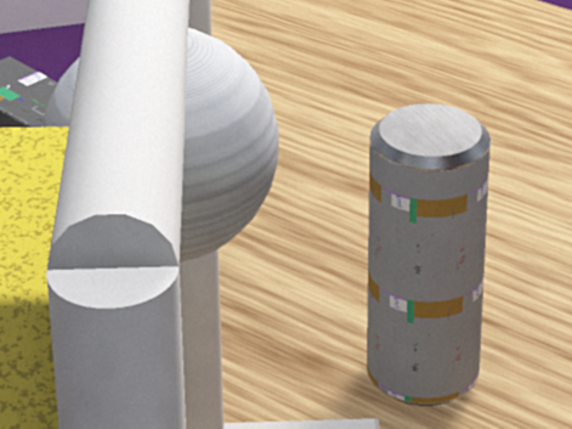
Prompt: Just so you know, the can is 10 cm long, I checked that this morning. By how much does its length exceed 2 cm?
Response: 8 cm

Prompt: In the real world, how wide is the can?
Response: about 4 cm

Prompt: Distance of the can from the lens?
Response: about 55 cm

